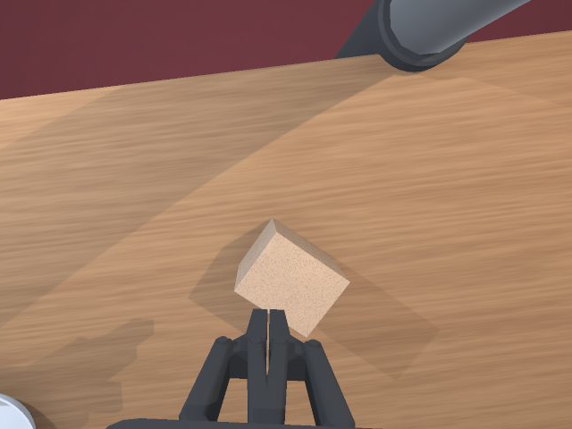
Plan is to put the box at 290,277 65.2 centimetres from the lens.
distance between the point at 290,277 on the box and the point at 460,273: 21.2 centimetres
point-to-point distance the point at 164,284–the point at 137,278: 3.1 centimetres
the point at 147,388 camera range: 32.4 centimetres
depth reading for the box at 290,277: 24.4 centimetres
